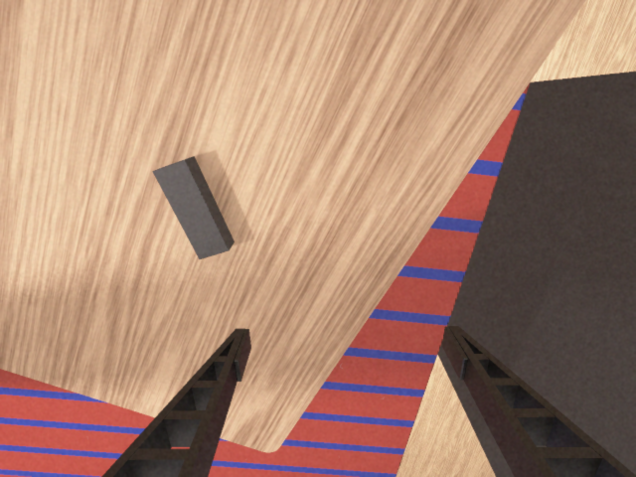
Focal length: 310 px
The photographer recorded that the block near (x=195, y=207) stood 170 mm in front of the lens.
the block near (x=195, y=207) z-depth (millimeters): 170
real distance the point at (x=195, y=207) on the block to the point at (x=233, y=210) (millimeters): 22
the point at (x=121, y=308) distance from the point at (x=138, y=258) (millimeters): 43
